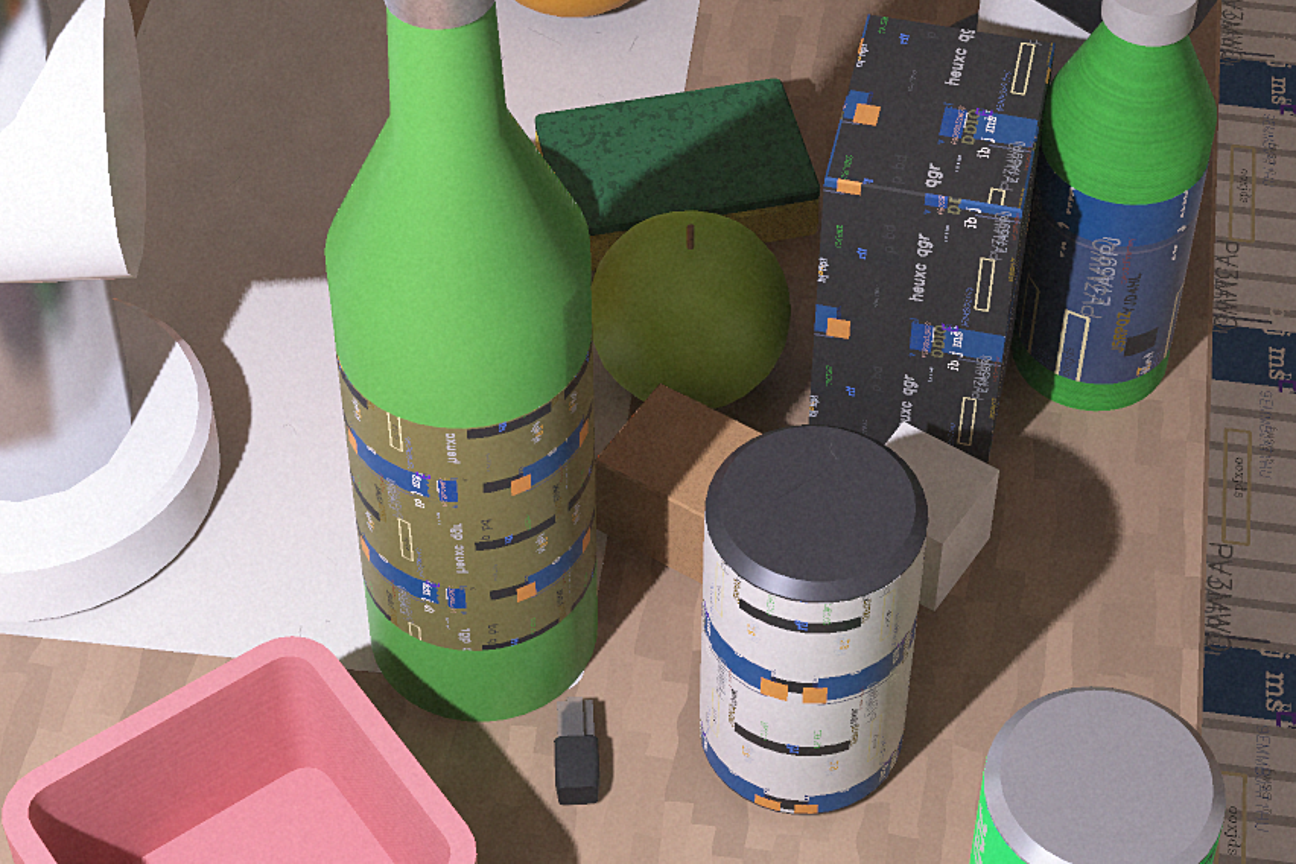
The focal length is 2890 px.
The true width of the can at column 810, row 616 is 64 millimeters.
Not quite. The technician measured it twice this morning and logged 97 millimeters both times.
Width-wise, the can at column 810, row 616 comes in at 97 millimeters.
